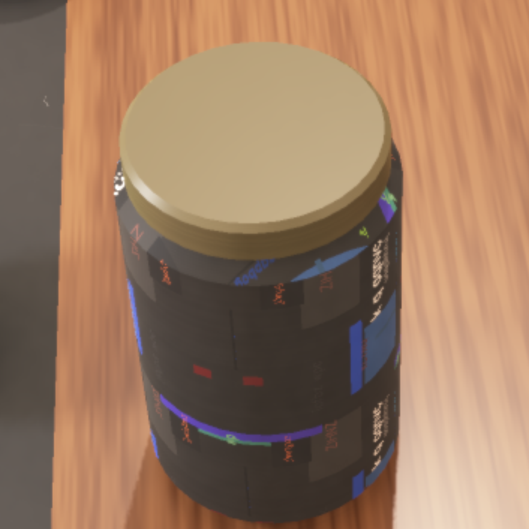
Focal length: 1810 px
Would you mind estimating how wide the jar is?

About 0.082 m across.

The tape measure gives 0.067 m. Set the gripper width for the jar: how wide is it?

0.067 m

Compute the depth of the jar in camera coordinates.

That's 0.413 m.

